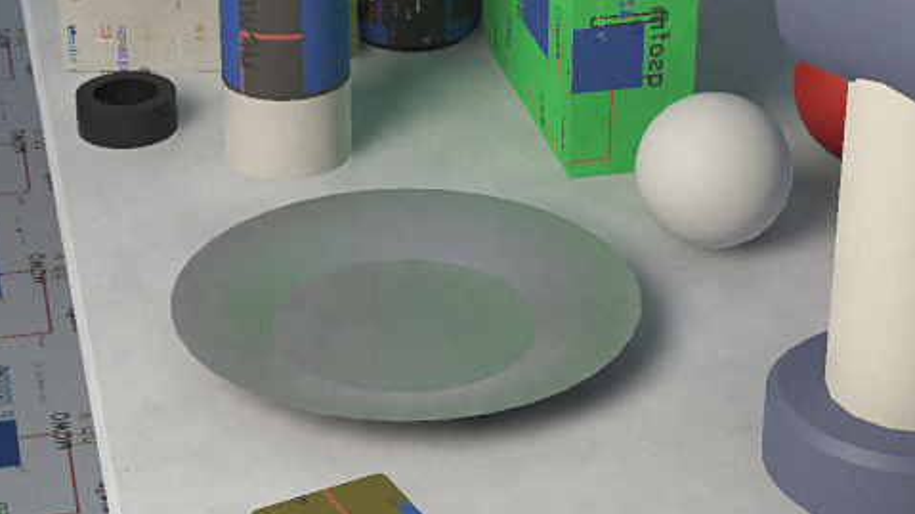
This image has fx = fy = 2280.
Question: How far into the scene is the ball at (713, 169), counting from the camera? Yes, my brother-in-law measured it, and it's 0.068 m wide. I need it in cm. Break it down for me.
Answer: Physical span = 6.8 cm (from the question)
Opposite edges: (637, 170), (791, 170)
Apparent span = 791 − 637 = 154 px
Distance from the camera = focal length × physical span / apparent span = 2280 × 6.8 / 154 = 100.7 cm
